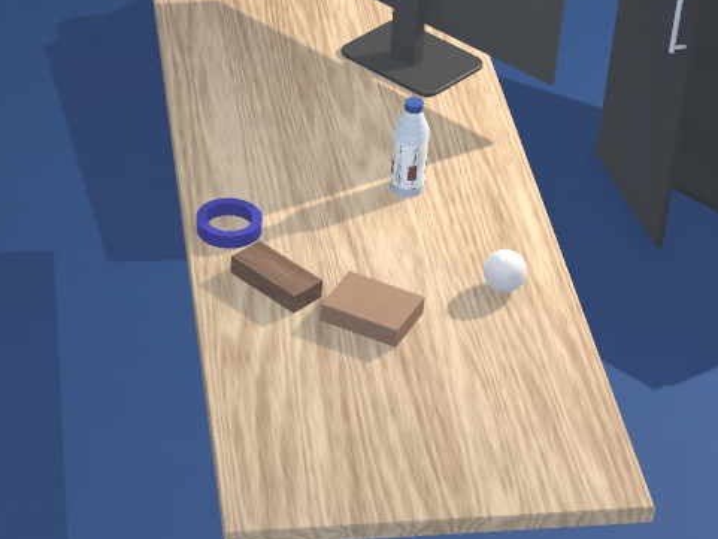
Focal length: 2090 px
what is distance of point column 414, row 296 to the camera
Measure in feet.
~10.4 feet
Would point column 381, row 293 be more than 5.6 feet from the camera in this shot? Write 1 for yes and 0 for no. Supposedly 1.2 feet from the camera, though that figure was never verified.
1
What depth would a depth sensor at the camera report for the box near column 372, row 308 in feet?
~10.3 feet
